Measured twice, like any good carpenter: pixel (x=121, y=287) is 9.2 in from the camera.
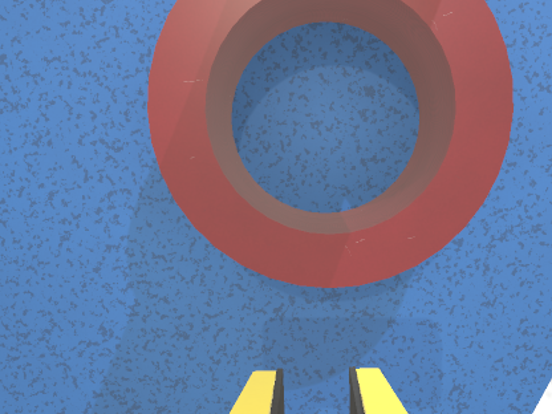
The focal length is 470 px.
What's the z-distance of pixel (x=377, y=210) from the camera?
About 7.5 in

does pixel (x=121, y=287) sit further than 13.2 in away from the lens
Nope

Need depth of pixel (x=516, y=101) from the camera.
About 8.2 in

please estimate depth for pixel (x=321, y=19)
About 8.1 in

